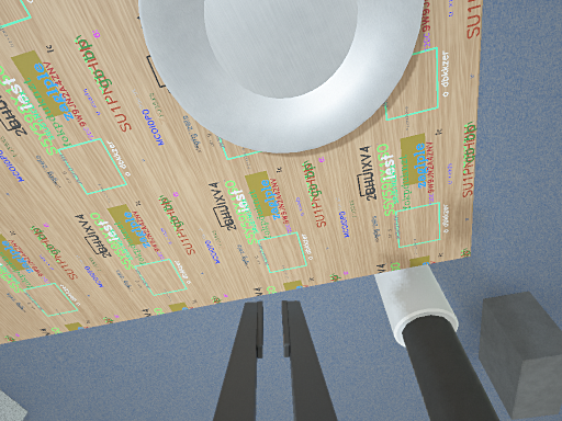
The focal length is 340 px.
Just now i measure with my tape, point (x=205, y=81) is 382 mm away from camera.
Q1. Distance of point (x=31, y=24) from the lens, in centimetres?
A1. 36.3 centimeters.

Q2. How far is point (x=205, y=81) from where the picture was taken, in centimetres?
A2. 38.2 centimeters from the camera.

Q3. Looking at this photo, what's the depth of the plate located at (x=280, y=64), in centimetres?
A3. The depth is 38 centimeters.

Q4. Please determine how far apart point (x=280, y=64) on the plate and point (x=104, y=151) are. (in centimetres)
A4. Straight line: 24.9 centimeters.

